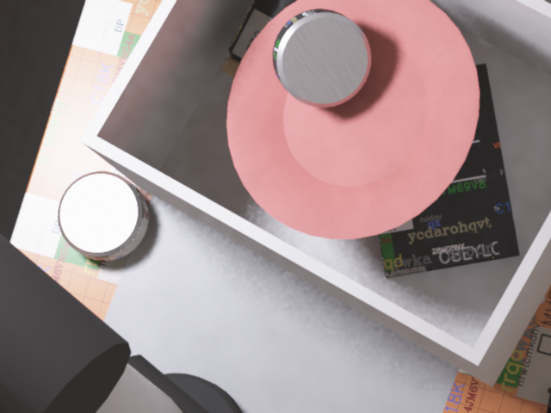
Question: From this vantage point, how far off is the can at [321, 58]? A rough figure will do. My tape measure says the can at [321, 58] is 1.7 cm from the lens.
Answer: About 1.7 m, going by the photo. Is 1.7 cm a typo?

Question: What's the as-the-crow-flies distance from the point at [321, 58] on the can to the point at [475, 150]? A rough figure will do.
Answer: That's roughly 0.2 m.

